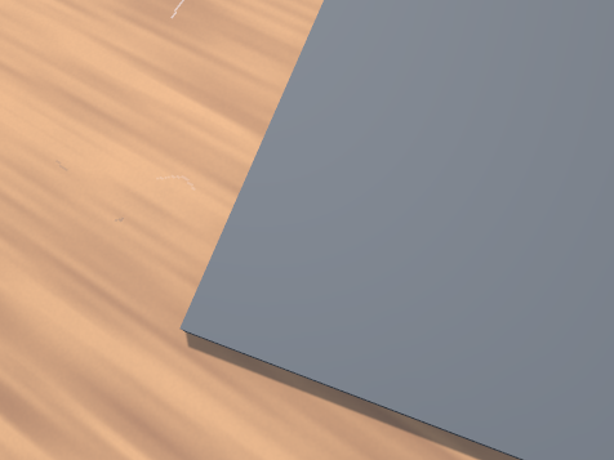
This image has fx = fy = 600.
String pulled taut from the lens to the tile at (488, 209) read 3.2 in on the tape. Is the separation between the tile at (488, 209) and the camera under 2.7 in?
no
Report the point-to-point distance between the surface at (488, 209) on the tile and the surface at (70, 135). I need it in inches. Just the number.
2.6
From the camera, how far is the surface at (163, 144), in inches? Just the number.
3.7
